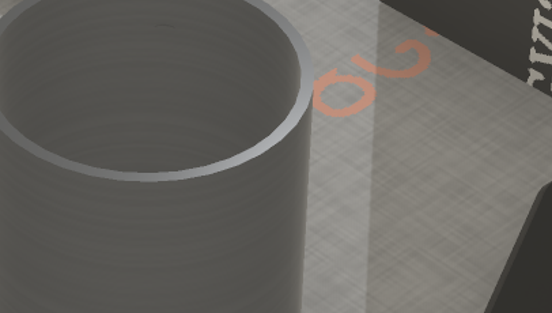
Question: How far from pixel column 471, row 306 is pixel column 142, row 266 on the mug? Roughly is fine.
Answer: 12 centimetres

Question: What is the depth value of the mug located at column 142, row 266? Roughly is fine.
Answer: 82 centimetres

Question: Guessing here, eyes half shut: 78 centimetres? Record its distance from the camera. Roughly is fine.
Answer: 82 centimetres

